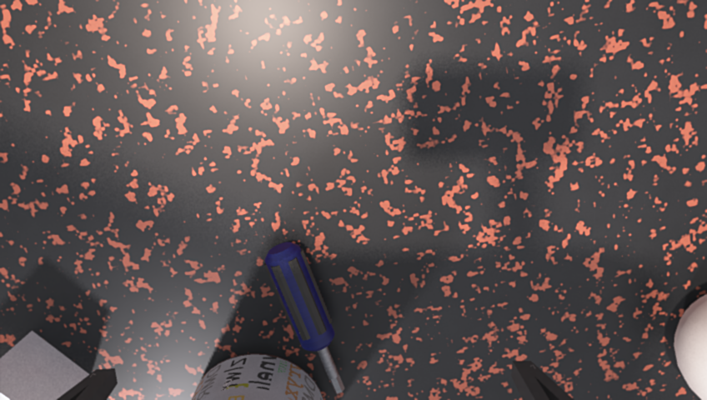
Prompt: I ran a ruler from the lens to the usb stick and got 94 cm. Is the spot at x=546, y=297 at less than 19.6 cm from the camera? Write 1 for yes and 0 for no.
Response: 0

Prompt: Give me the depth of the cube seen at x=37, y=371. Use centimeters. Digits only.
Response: 25

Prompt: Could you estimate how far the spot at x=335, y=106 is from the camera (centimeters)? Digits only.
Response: 23.1

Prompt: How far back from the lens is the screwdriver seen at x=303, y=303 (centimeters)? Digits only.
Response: 24

